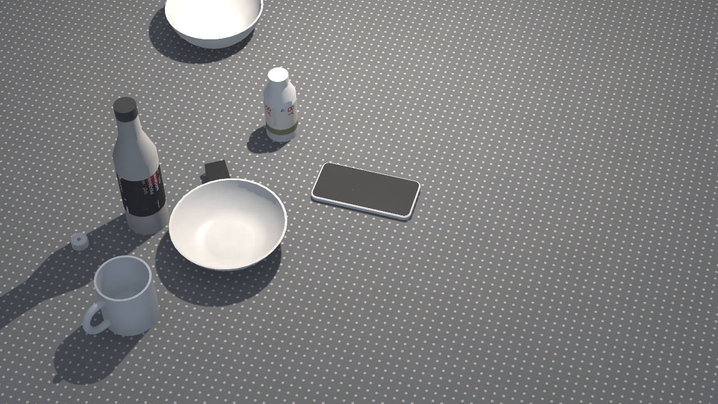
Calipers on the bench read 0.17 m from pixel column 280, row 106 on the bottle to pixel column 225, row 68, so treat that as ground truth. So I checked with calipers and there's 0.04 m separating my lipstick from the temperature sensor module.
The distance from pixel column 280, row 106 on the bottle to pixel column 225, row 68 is 0.17 m.
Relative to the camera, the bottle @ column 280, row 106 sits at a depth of 1.57 m.
